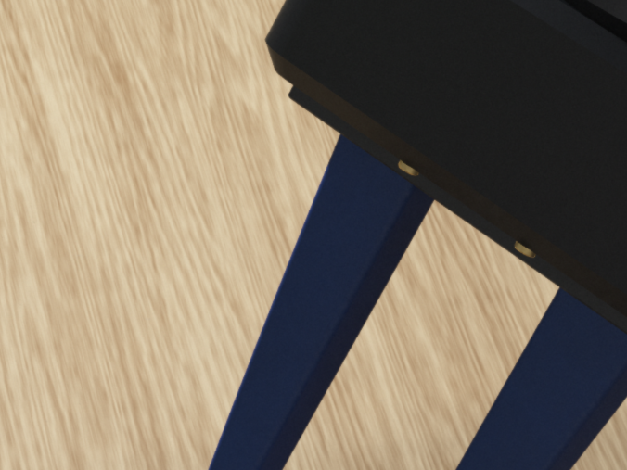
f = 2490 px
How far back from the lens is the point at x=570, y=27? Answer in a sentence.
The camera is 514 millimeters from the point at x=570, y=27.
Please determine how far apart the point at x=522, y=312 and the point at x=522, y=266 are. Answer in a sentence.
I'd say 51 millimeters.
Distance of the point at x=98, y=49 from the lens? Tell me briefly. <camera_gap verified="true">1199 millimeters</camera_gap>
1199 millimeters, as you mentioned.
